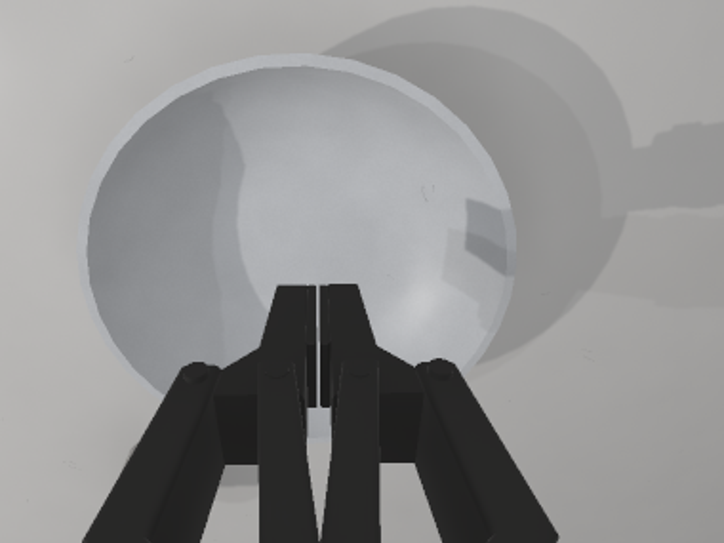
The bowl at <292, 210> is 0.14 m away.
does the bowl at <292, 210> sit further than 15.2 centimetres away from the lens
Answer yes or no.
no
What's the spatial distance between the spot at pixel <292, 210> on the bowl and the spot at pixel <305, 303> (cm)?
about 5.5 centimetres
